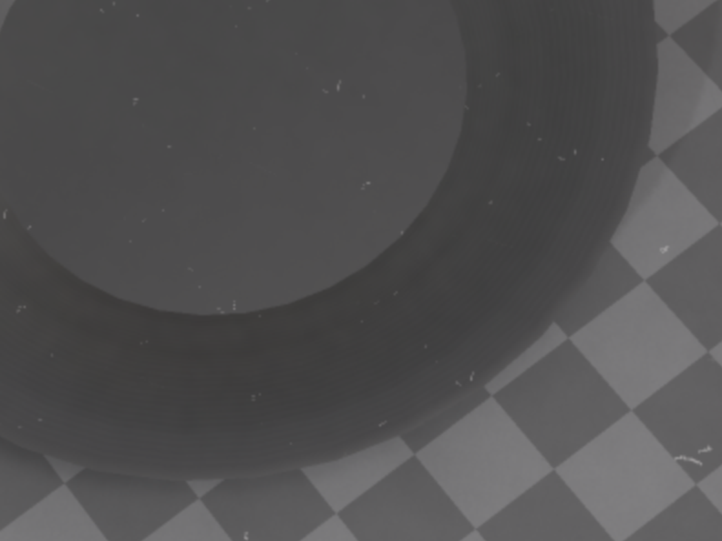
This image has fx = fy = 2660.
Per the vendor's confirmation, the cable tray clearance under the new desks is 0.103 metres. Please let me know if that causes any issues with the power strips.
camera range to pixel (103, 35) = 0.575 metres.
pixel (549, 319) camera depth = 0.529 metres.
